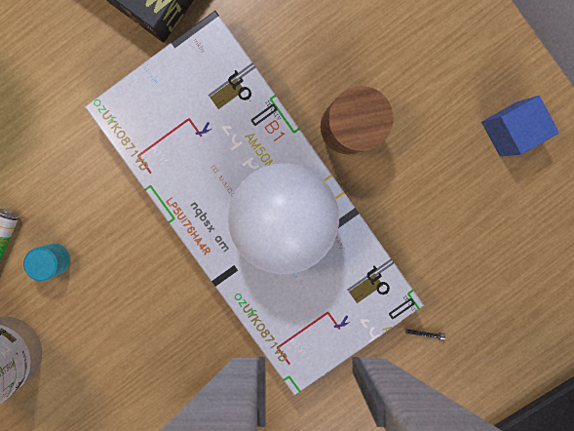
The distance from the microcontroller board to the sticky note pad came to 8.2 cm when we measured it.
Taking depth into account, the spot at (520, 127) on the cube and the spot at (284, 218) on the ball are 15.8 cm apart.
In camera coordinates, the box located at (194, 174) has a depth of 26 cm.
